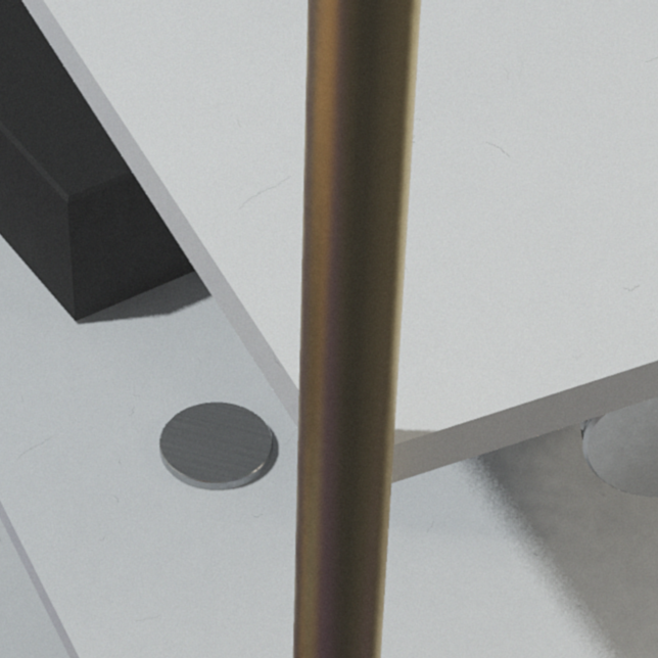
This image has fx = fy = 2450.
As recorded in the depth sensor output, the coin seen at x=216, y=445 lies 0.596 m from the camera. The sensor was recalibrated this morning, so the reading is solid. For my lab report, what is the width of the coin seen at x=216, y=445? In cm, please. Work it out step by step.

Distance = 59.6 cm, as given
Edge pixels: (159, 445), (272, 445)
Apparent size = 272 − 159 = 113 px
True size = distance × apparent size ÷ focal length = 59.6 × 113 ÷ 2450 = 2.7 cm
